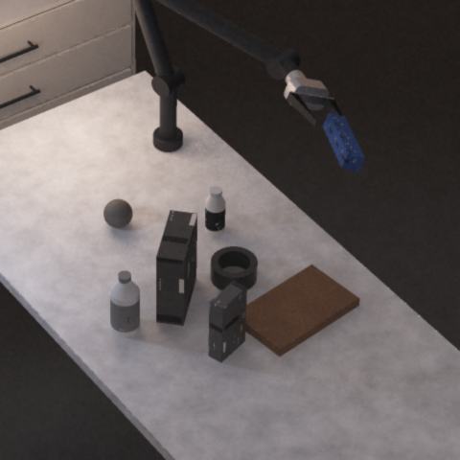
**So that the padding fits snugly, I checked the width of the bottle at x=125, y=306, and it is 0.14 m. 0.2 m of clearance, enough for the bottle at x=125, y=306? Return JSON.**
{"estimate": true}

